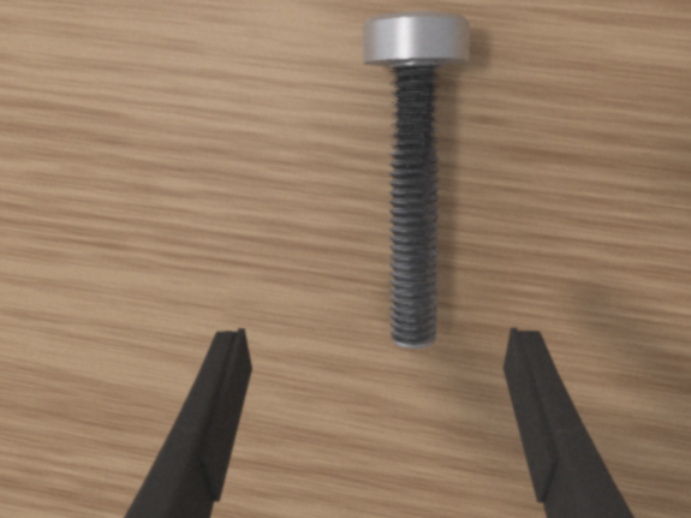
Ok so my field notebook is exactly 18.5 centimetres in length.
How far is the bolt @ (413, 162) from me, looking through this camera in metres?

Estimated at 0.204m.

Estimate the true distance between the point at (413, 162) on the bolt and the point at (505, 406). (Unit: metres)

About 0.123m.

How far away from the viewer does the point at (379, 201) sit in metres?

Around 0.236m.

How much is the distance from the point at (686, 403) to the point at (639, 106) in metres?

That's roughly 0.13m.

